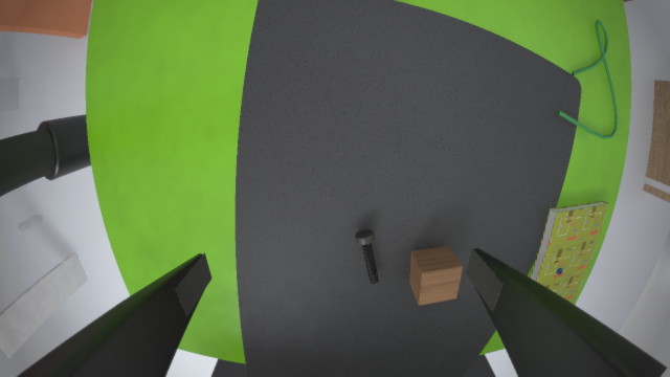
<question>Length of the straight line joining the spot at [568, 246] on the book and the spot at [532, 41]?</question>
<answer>27.4 centimeters</answer>
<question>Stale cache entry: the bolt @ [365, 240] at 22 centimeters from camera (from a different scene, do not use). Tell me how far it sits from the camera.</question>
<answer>24 centimeters</answer>
